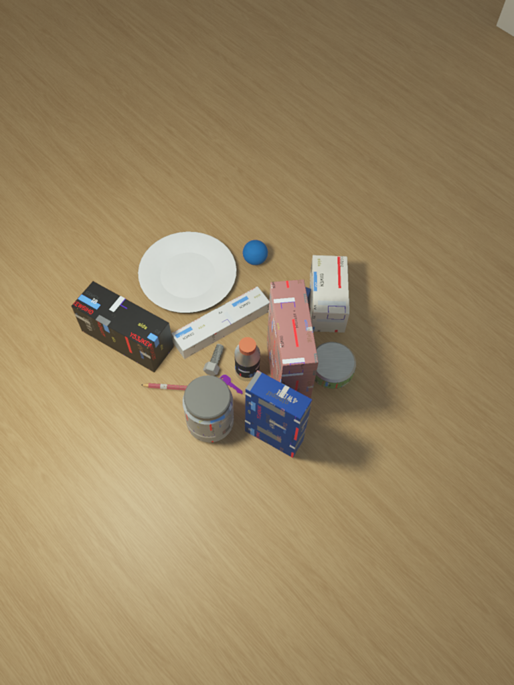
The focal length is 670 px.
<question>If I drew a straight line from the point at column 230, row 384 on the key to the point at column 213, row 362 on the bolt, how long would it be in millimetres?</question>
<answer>52 millimeters</answer>
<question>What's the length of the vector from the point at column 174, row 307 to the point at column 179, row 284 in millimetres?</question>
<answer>63 millimeters</answer>
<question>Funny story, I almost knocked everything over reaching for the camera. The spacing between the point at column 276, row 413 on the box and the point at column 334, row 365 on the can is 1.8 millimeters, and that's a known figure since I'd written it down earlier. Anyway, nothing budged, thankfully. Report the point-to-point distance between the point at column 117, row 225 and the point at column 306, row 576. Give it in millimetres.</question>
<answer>808 millimeters</answer>
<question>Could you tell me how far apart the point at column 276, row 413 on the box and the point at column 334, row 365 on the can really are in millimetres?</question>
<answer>Roughly 220 millimeters. The 1.8 millimeters figure must have the wrong number or unit.</answer>
